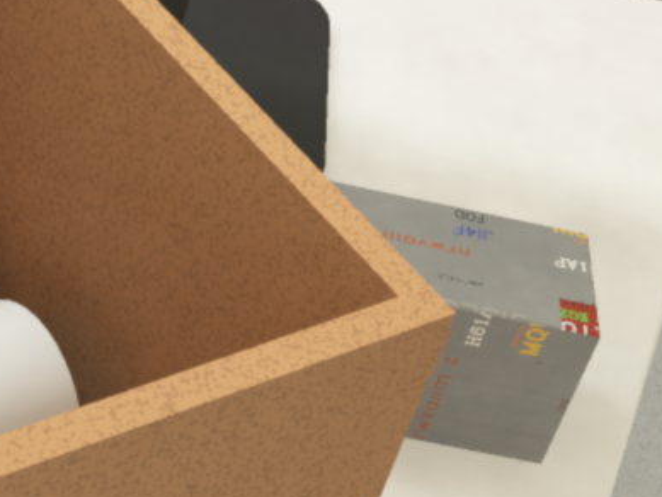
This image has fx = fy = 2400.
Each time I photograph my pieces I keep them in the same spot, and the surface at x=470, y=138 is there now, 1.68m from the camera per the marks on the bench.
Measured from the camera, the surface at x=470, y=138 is 1.68m away.
